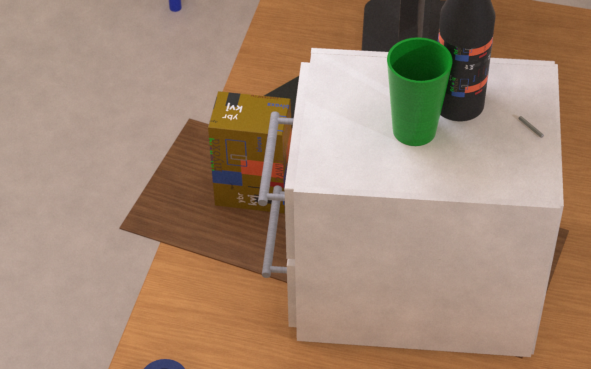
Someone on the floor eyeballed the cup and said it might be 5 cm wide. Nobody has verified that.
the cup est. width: 6 cm
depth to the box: 181 cm
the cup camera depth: 151 cm
